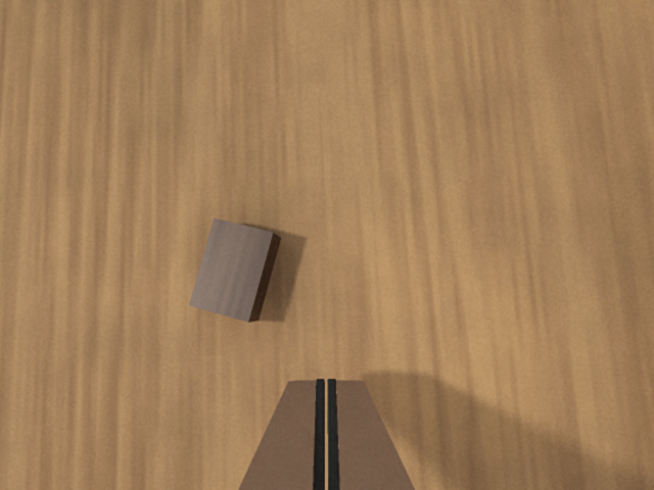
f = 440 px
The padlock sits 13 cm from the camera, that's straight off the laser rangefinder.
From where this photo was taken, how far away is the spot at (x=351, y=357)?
14.2 cm

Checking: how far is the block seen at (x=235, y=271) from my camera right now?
13.8 cm

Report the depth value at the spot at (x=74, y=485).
14.7 cm

